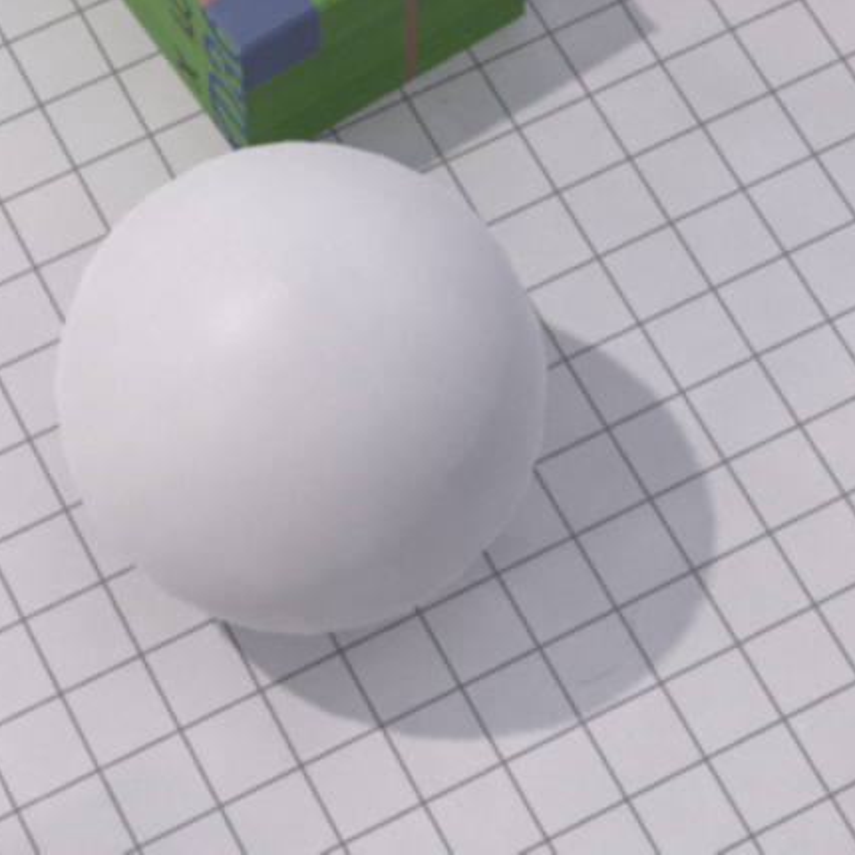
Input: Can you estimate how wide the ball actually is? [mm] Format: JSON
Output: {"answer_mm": 65}
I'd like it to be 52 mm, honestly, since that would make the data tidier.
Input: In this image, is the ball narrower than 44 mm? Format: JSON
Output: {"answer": false}
